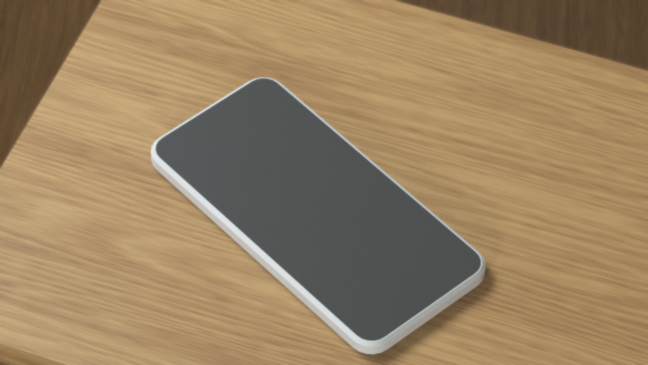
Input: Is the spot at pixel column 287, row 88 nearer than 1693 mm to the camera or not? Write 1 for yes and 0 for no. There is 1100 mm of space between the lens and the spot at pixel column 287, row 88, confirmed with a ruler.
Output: 1
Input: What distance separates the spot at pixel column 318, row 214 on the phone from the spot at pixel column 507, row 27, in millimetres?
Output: 1903 mm
